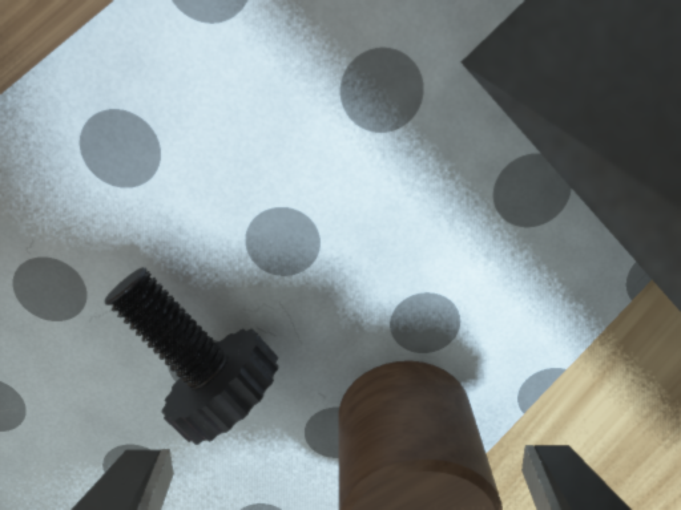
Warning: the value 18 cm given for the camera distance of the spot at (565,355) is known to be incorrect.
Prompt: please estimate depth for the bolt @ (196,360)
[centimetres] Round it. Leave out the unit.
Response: 11

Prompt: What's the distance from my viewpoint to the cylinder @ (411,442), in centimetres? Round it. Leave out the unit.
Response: 11

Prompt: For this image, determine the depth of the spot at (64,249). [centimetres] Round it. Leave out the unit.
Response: 12

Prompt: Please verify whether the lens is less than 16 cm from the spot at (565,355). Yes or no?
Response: yes

